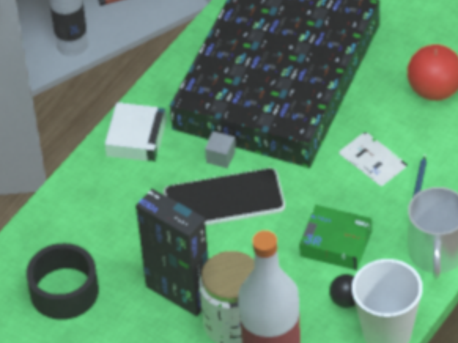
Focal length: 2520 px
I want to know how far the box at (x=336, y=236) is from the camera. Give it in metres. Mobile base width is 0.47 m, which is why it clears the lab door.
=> About 3.42 m
